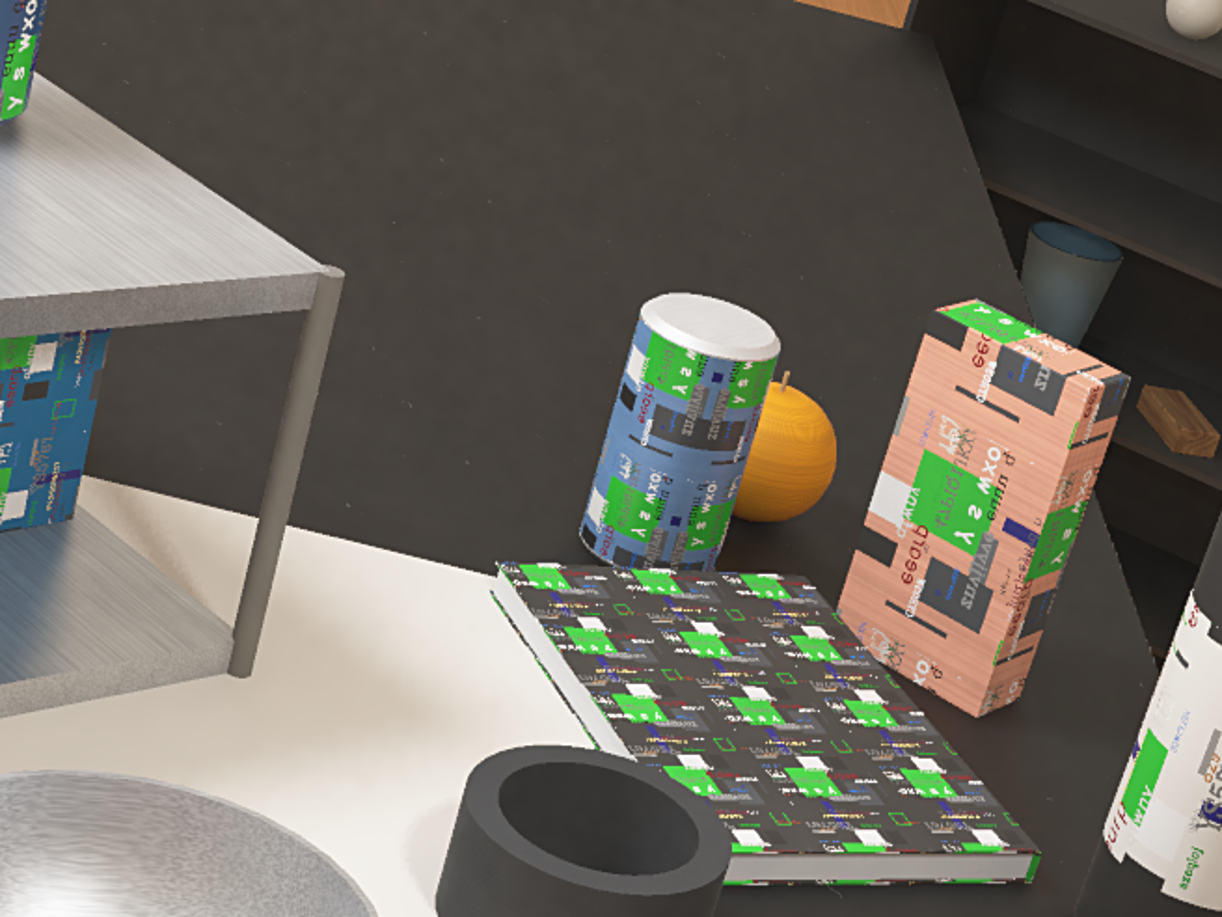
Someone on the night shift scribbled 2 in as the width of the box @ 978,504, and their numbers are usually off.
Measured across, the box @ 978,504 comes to 4 in.
